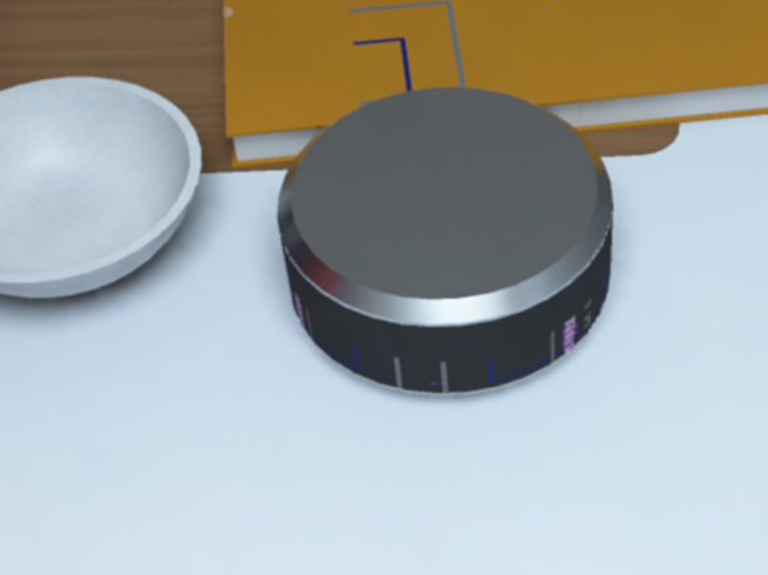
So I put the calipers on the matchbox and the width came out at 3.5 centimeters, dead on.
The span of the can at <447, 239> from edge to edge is 8.1 centimeters.
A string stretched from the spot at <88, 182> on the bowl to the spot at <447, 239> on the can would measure 12.1 centimeters.
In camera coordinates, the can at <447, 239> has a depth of 38.8 centimeters.
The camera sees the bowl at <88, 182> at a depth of 44.7 centimeters.
